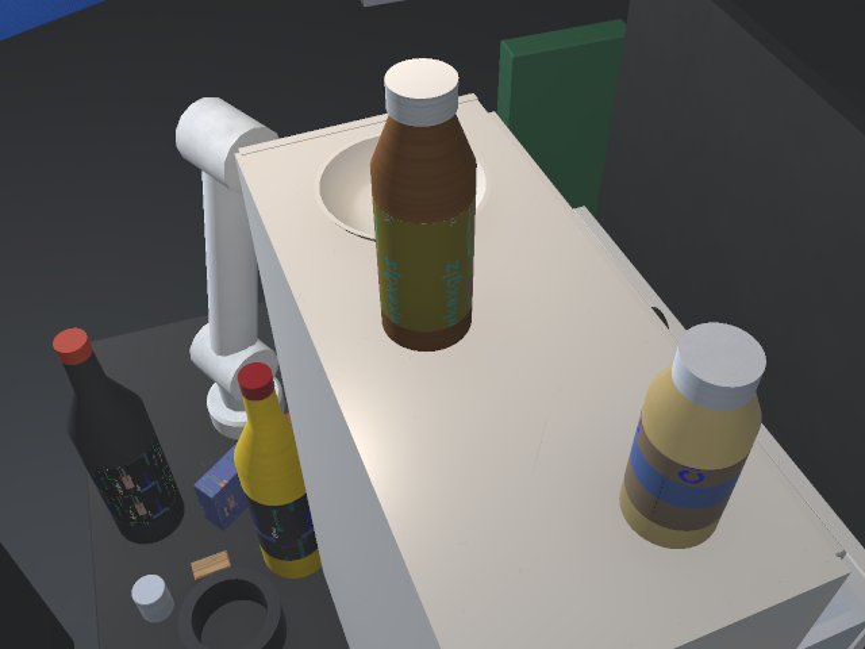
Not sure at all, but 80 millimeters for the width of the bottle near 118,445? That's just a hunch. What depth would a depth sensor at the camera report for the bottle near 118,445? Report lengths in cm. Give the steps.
Actual span ≈ 7.2 cm
Edges: (79, 451), (147, 417)
Span in pixels = √((147 - 79)² + (451 - 417)²) = 76 px
Focal length ≈ 880 px
Distance = focal length · actual span / span in pixels = 880 · 7.2 / 76 = 83.4 cm
